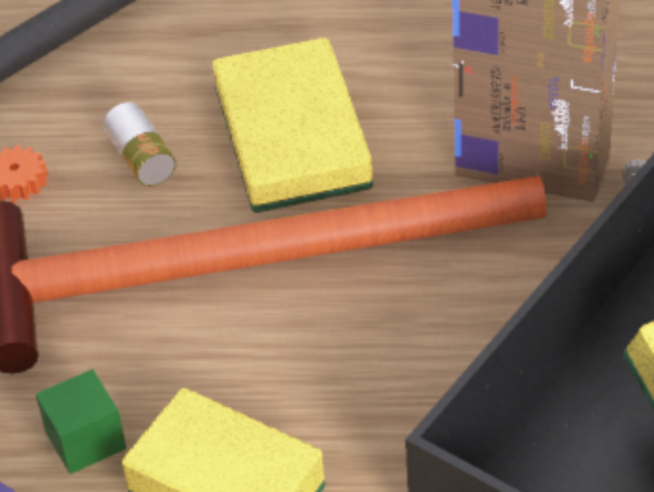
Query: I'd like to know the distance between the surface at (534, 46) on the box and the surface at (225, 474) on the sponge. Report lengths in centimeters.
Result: Roughly 29.6 cm
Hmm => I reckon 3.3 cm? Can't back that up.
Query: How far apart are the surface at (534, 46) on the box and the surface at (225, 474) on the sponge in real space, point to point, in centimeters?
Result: Roughly 29.6 cm
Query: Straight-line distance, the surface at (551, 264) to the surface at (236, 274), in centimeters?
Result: Roughly 18.2 cm
